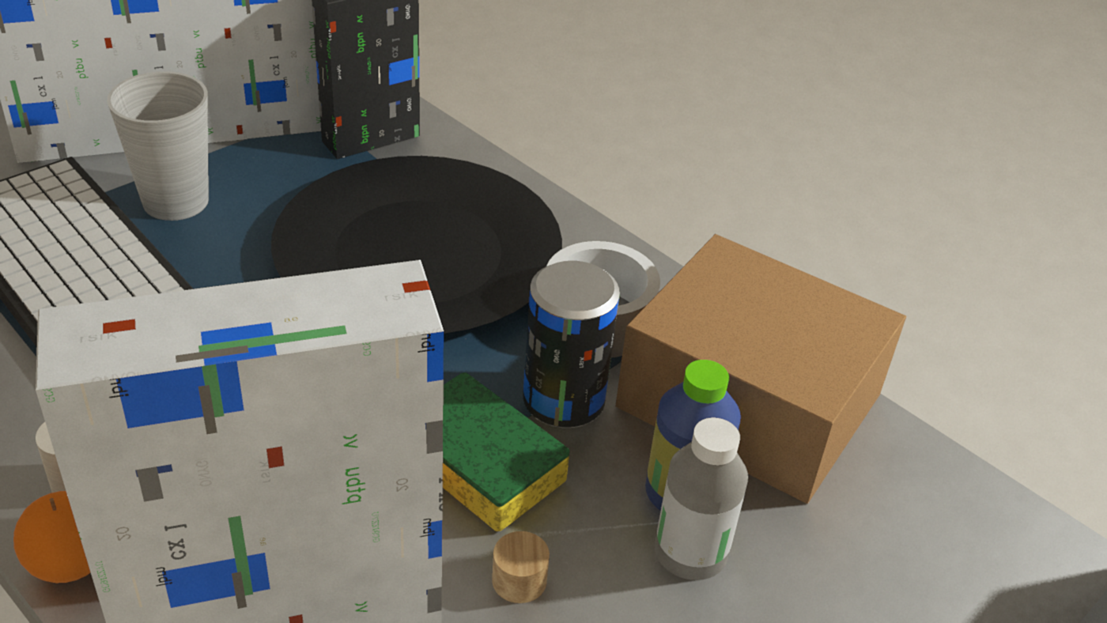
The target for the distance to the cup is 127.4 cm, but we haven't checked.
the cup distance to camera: 106 cm
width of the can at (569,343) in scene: 6.4 cm
